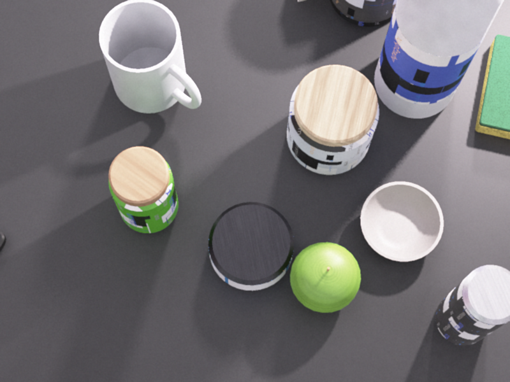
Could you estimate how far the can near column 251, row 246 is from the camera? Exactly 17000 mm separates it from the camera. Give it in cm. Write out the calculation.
17000 mm can't be right, so I'll go by the picture.
Real span ≈ 8.4 cm
Edge pixels: (208, 246), (293, 246)
Apparent span = 293 - 208 = 85 px
Focal length ≈ 980 px
Distance from the camera = focal length * real span / apparent span = 980 * 8.4 / 85 = 96.8 cm
